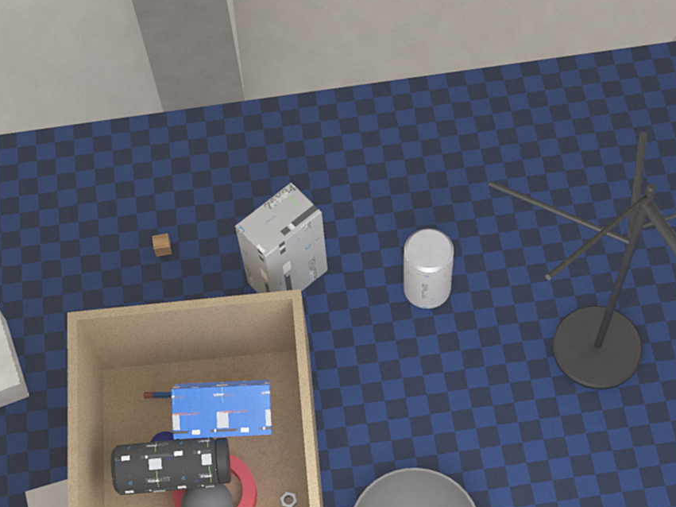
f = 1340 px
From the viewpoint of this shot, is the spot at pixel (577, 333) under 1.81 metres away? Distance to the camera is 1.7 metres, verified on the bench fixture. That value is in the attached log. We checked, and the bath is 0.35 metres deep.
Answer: yes
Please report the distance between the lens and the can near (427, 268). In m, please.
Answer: That's 1.64 metres.
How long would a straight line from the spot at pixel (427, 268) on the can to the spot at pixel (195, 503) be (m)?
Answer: I get 0.4 metres.
